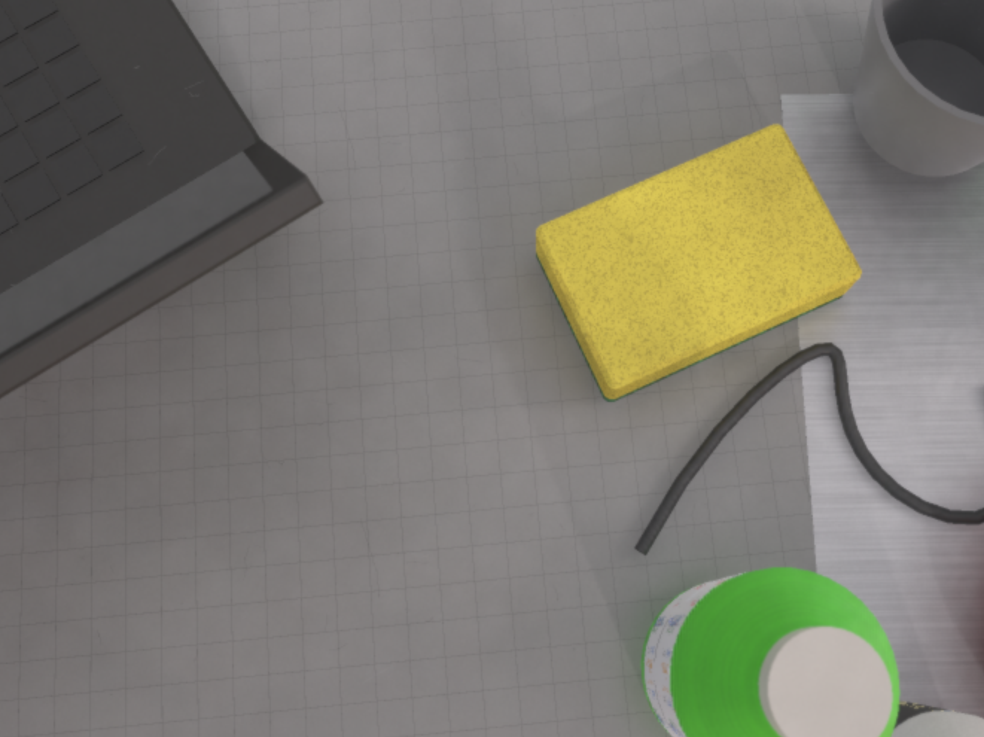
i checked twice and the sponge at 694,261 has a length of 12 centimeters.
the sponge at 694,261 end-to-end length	12 centimeters.
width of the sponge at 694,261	7.9 centimeters.
